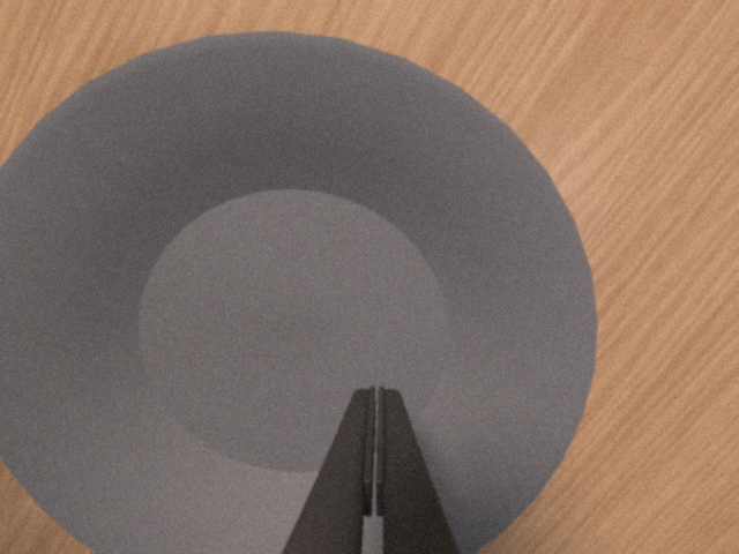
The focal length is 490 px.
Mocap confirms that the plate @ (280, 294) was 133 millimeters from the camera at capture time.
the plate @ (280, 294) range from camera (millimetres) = 133
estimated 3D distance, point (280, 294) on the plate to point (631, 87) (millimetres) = 105
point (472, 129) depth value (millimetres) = 107
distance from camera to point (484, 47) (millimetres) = 121
